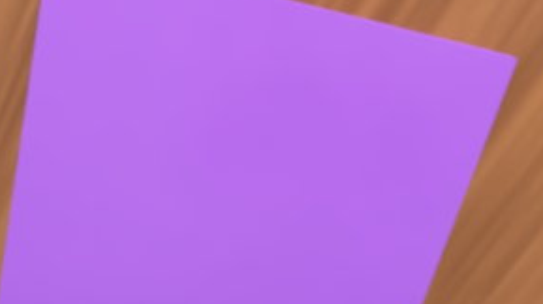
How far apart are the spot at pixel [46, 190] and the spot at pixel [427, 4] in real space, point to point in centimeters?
8.8 cm
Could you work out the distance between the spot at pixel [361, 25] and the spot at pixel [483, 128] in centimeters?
3.1 cm
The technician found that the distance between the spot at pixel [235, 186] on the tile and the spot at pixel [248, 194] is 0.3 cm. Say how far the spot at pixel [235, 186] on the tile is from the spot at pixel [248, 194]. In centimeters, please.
0.3 cm
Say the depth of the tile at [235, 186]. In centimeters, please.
12.6 cm
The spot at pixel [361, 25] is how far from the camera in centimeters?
11.6 cm
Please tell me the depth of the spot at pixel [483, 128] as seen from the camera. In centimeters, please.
12 cm
